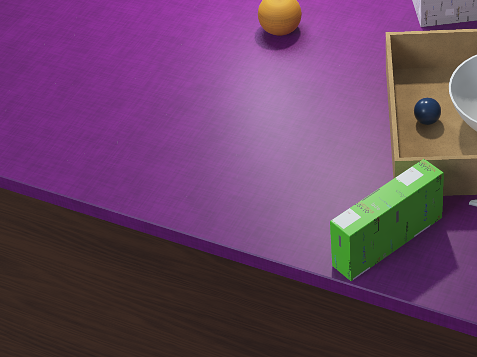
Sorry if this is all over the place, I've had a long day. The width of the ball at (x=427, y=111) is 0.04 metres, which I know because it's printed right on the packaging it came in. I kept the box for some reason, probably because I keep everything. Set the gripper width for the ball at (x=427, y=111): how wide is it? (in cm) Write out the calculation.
Real size ≈ 4.0 cm (as stated)
No estimate is needed, so the answer is 4.0 cm.
